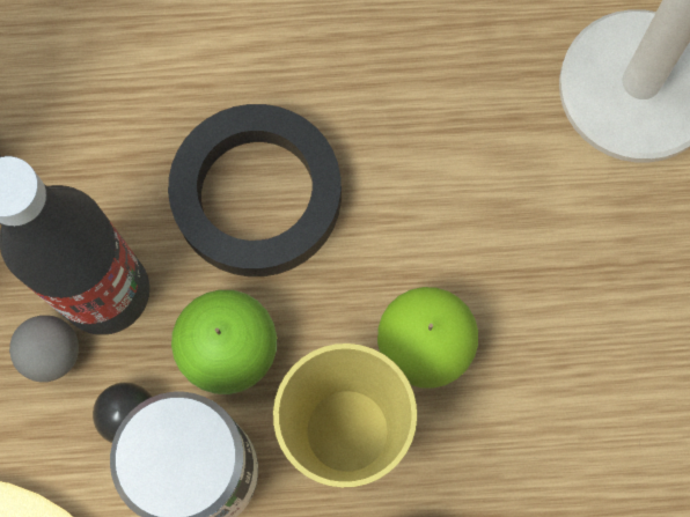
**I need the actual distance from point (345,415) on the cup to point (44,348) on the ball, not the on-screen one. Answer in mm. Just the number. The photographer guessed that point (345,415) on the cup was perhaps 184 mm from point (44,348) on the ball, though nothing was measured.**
194

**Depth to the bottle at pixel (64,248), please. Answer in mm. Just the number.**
649

